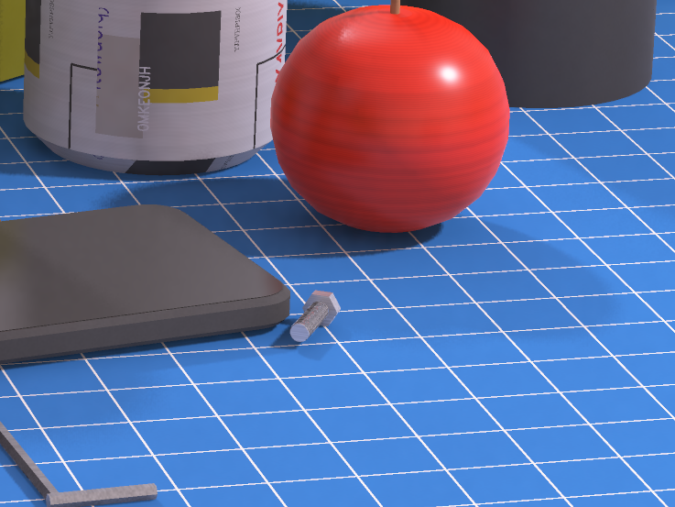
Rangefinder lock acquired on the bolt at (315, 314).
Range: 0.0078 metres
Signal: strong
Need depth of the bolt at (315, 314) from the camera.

I think there's been a mix-up: it looks like 1.223 metres, not 0.0078 metres.

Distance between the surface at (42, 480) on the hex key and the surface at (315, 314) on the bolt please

Approximately 0.124 metres

